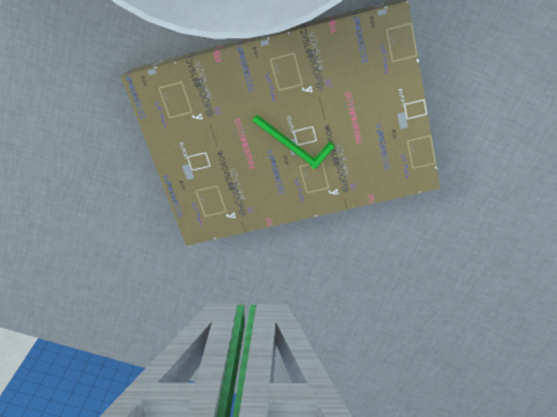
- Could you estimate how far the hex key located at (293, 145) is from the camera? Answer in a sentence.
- Relative to the camera, the hex key located at (293, 145) sits at a depth of 0.382 m.
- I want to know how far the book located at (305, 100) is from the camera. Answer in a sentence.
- The z-distance from the camera to the book located at (305, 100) is 0.374 m.
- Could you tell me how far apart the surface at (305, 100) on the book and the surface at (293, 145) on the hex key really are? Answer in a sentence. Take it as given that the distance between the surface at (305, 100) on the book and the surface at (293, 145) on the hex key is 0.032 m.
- The direct distance between the surface at (305, 100) on the book and the surface at (293, 145) on the hex key works out to 0.032 m.
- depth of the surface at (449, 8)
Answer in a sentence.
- Seen from the camera, the surface at (449, 8) lies at a depth of 0.394 m.
